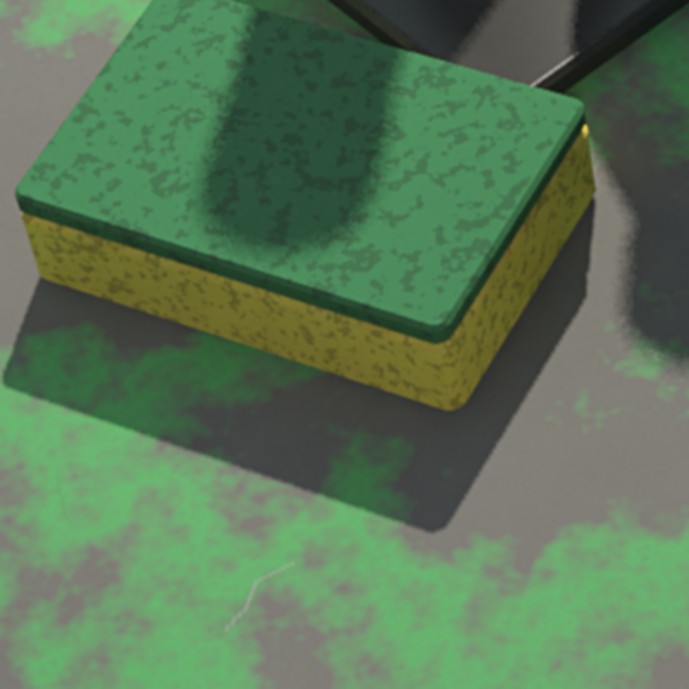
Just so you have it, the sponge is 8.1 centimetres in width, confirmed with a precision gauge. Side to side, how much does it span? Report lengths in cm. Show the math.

Physical size = 8.1 cm (given)
There's nothing to calculate: the width is 8.1 cm.
